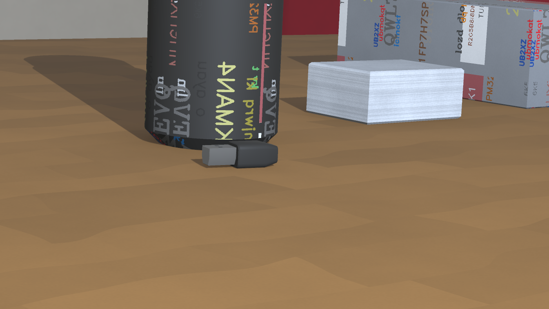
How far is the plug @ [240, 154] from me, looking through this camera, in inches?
21.8

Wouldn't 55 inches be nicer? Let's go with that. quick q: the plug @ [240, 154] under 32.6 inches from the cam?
Yes.

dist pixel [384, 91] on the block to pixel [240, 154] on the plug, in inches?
6.8

